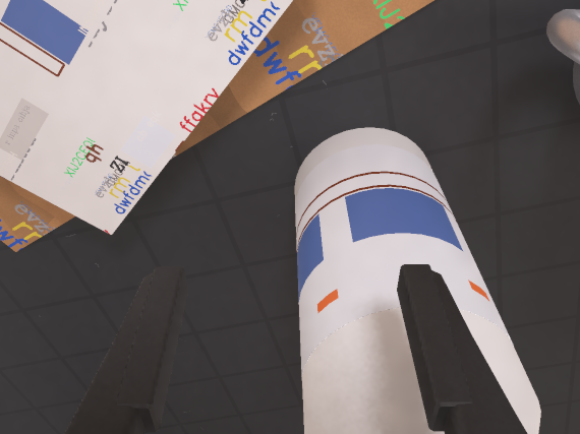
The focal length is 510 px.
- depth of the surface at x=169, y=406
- 336 mm
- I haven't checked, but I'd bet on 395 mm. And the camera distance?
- 336 mm
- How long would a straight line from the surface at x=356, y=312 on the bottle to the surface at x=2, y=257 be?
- 202 mm
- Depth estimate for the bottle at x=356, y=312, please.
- 139 mm
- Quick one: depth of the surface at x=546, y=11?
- 189 mm
